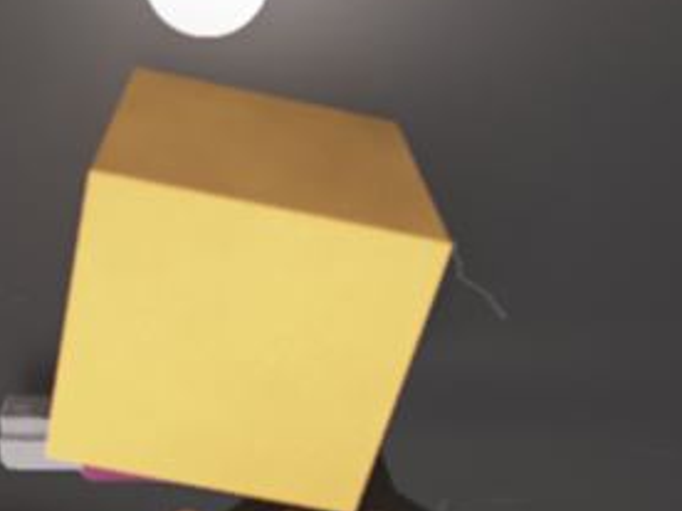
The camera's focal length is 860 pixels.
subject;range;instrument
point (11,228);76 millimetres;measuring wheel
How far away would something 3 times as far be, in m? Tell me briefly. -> Going by the figure you gave, it's 0.228 metres.
